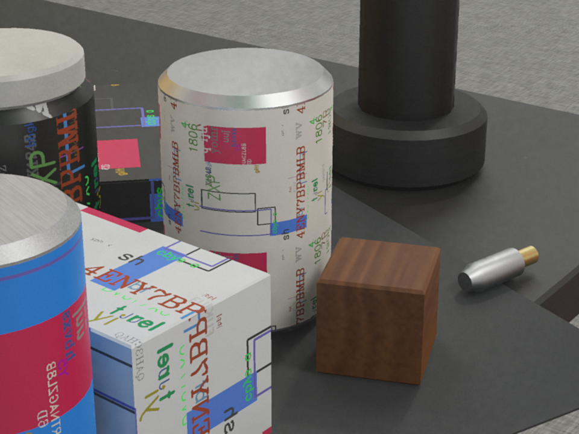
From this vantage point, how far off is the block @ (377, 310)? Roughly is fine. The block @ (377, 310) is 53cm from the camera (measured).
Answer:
53cm.
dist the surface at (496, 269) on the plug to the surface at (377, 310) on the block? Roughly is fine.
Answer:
10cm.
